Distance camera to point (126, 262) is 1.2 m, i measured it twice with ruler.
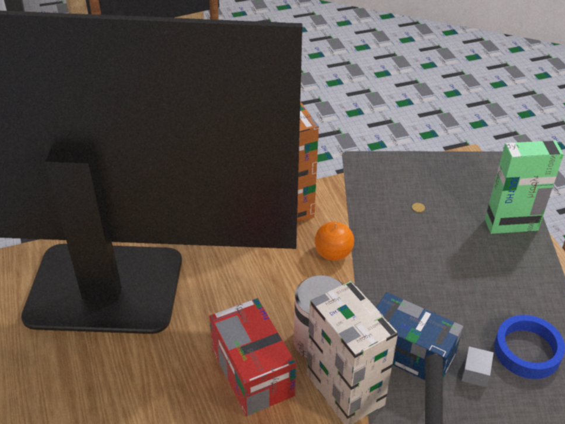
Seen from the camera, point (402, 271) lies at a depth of 1.2 m.
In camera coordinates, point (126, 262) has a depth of 1.2 m.
